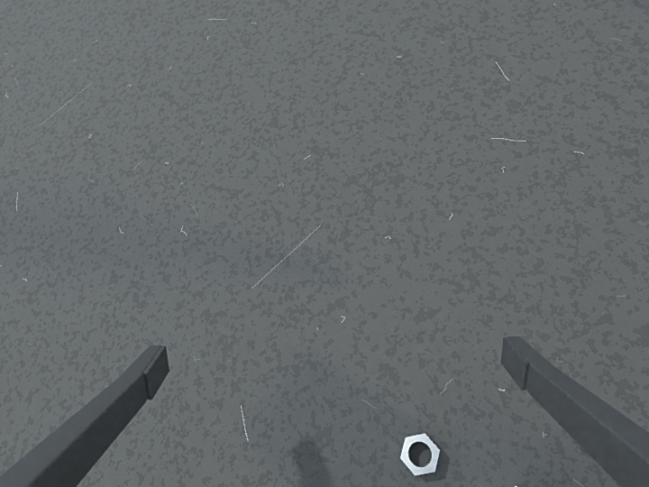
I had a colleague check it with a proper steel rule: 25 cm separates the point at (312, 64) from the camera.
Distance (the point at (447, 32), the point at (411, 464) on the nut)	21.6 cm.
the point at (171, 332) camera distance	20.6 cm.
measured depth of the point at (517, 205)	18.7 cm.
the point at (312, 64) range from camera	25 cm.
